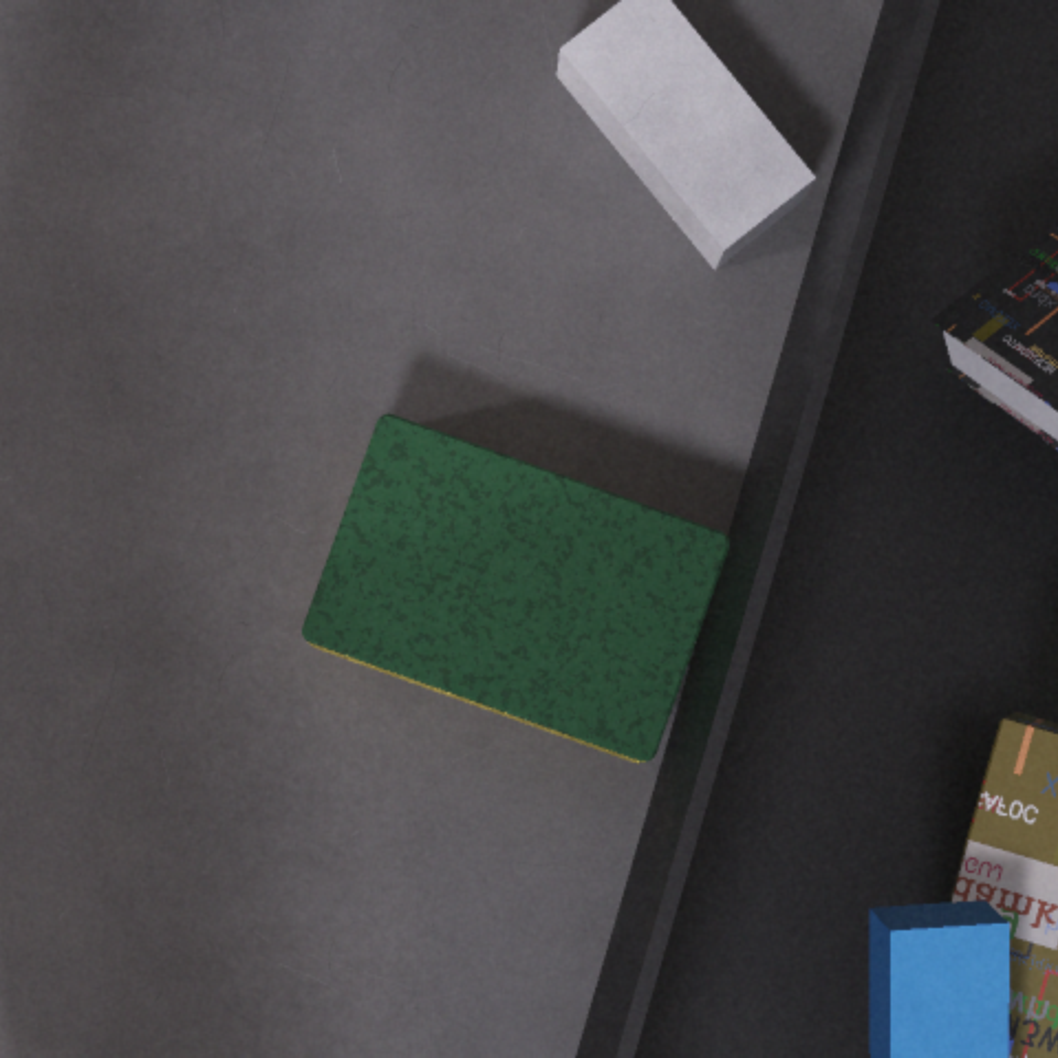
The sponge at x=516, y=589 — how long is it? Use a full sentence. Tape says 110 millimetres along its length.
The true length of the sponge at x=516, y=589, not its pixel size, is 110 millimetres.

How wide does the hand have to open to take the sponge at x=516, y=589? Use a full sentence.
The span of the sponge at x=516, y=589 from edge to edge is 72 millimetres.

